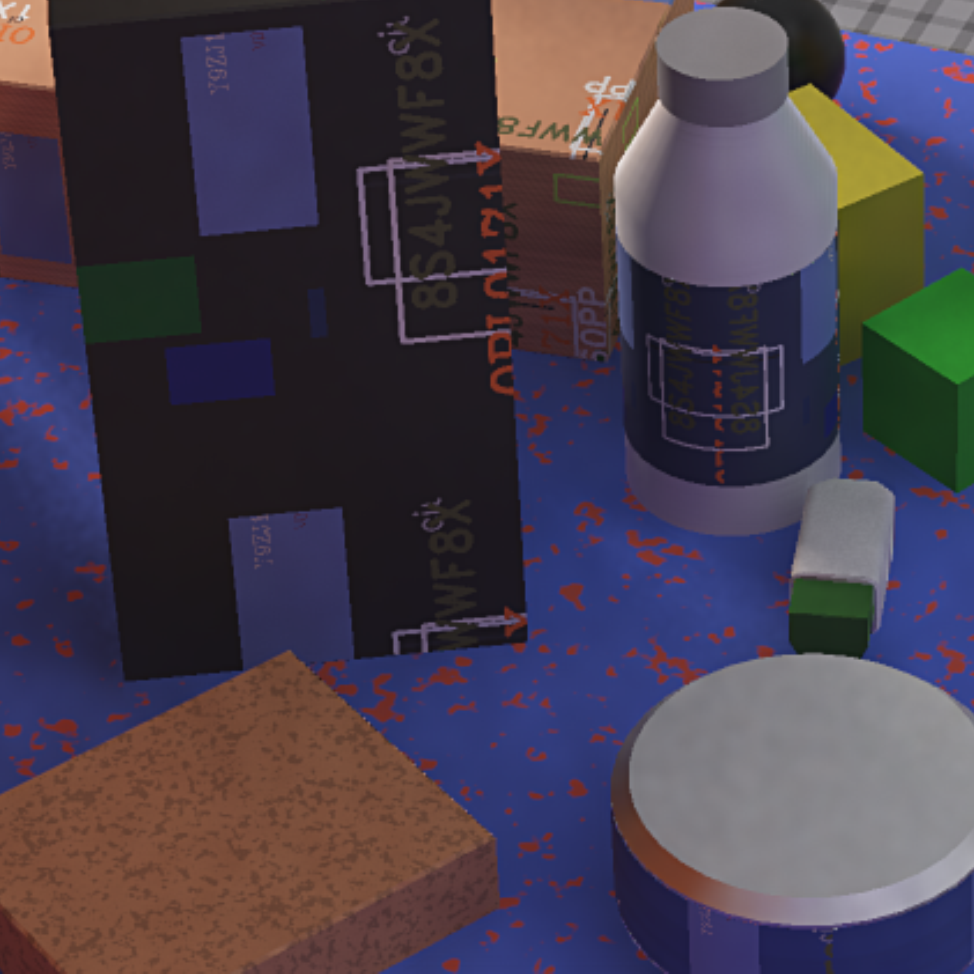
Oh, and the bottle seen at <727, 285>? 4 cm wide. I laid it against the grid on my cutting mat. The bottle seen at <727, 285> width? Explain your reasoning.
Physical size = 4.0 cm, as given
So the width is 4.0 cm.
